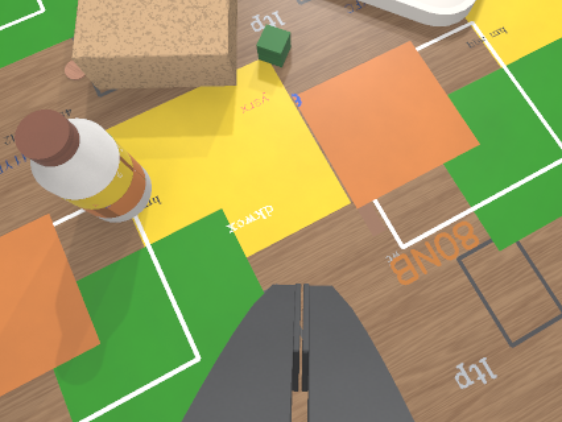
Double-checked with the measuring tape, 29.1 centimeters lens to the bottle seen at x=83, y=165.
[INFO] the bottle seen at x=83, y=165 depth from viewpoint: 29.1 centimeters.
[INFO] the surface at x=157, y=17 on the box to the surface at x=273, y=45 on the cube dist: 9.1 centimeters.
